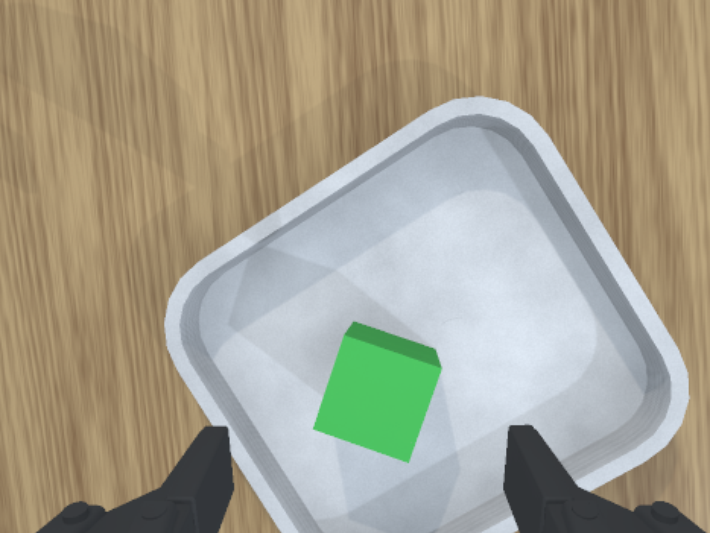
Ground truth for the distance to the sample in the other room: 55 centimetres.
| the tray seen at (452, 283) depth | 21.6 centimetres |
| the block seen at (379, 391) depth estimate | 18.3 centimetres |
